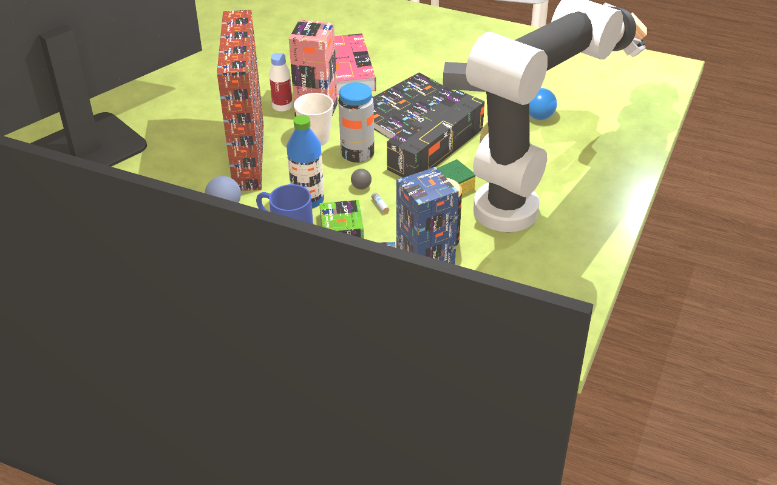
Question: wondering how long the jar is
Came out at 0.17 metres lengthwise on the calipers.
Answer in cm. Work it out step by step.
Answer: Physical span ≈ 17.0 cm (given)
So the length is 17.0 cm.
